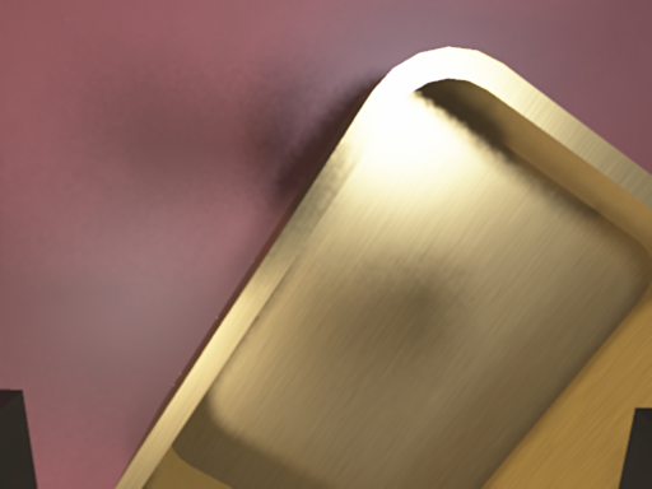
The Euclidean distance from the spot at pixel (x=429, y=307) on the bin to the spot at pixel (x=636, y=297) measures 3.1 in.
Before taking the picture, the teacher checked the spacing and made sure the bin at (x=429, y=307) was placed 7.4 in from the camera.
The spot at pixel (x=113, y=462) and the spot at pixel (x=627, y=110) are 9.5 in apart.
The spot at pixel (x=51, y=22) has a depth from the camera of 6.5 in.
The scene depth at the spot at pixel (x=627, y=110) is 6.9 in.
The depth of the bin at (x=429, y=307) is 7.4 in.
